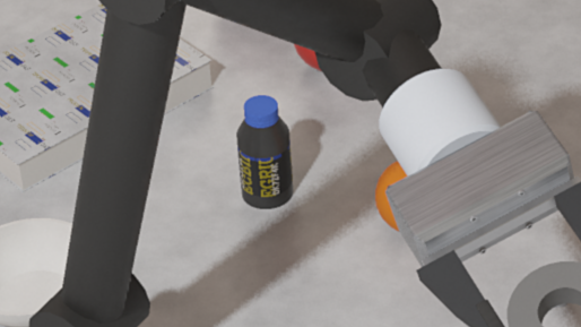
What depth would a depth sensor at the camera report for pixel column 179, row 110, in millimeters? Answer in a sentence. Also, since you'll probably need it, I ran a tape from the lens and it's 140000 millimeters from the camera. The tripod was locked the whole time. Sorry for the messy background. About 1747 millimeters, going by the photo. Is 140000 millimeters a typo?
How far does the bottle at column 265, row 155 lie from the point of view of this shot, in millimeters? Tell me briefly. Depth: 1589 millimeters.
